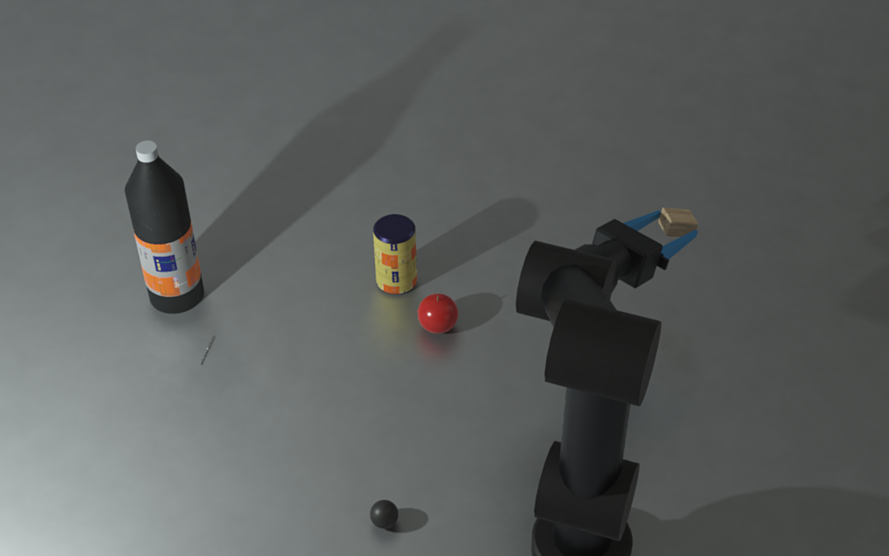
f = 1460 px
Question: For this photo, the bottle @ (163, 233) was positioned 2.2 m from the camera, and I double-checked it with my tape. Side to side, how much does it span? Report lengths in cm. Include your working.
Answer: Depth ≈ 220.0 cm (from the question)
Edges: (134, 233), (190, 220)
Size in pixels = √((190 − 134)² + (233 − 220)²) = 57 px
True size = depth × size in pixels / focal length = 220.0 × 57 / 1460 = 8.6 cm
